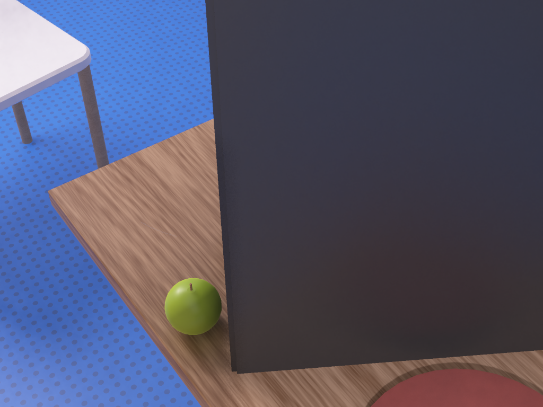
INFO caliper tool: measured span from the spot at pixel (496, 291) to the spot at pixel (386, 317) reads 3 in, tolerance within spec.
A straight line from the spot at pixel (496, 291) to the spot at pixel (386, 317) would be 3 in long.
